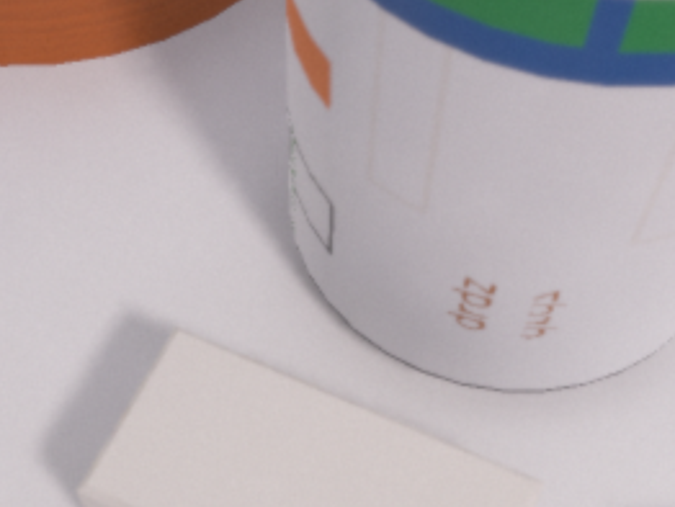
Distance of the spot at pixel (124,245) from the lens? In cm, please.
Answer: approx. 18cm
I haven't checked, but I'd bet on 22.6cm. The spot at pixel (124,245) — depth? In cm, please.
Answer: approx. 18cm
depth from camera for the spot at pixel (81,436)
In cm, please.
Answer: approx. 16.2cm
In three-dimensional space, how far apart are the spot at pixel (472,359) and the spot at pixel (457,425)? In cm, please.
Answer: approx. 1.3cm
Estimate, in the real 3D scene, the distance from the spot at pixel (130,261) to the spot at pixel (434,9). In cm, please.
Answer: approx. 8.4cm
